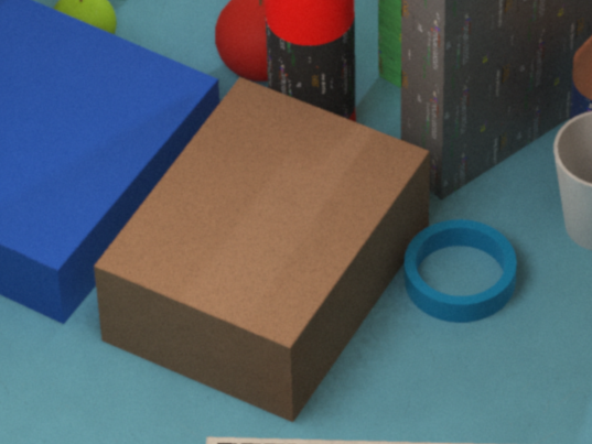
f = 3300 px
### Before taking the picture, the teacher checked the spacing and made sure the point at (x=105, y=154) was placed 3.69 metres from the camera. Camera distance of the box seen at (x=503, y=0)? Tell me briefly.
That's 3.59 metres.

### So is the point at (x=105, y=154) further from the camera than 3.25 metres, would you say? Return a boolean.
True

